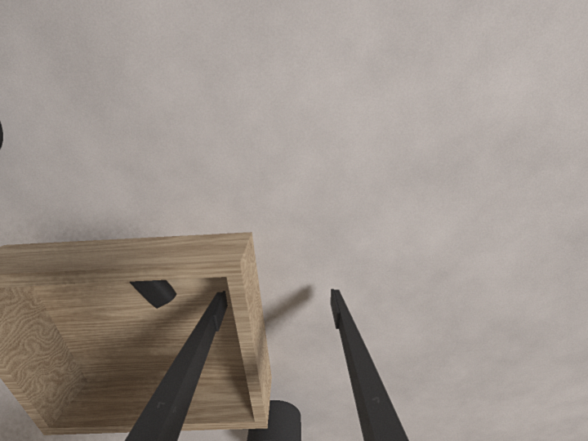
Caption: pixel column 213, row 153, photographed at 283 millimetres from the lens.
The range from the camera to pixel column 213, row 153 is 283 millimetres.
